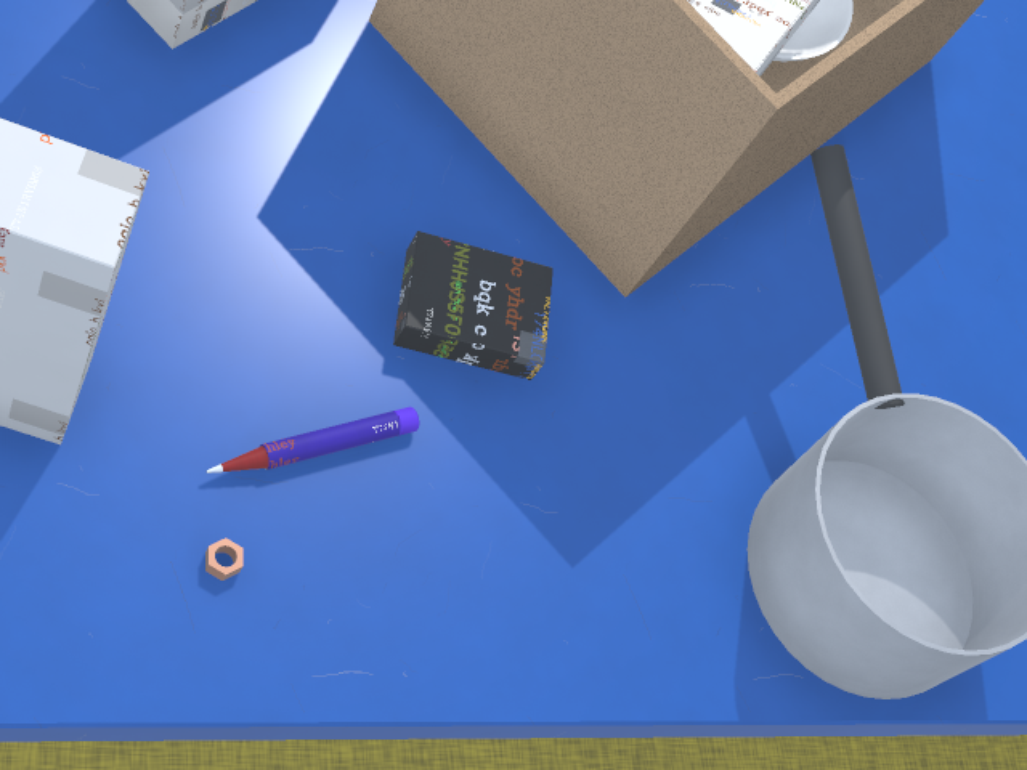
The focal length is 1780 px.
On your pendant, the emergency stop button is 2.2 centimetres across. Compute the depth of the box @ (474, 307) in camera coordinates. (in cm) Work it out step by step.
True size ≈ 9.5 cm
Edge pixels: (402, 287), (548, 324)
Apparent size = √((548 − 402)² + (324 − 287)²) = 151 px
Depth = focal length × true size / apparent size = 1780 × 9.5 / 151 = 112.0 cm
